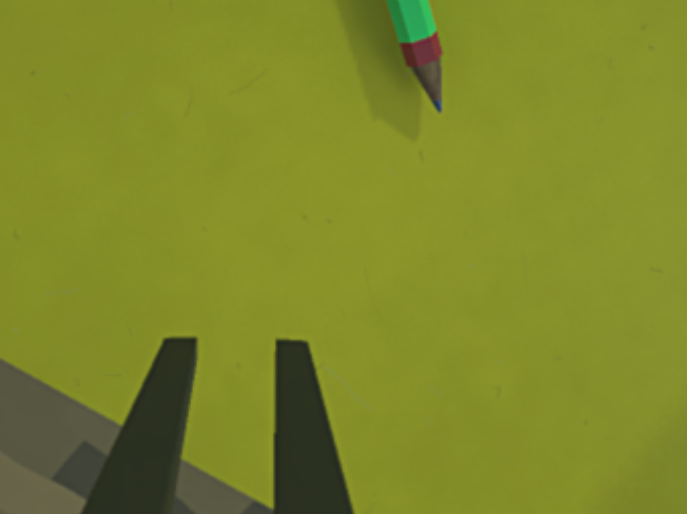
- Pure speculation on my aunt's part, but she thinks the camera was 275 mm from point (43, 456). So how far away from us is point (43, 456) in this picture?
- 228 mm
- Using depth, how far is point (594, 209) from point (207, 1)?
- 100 mm
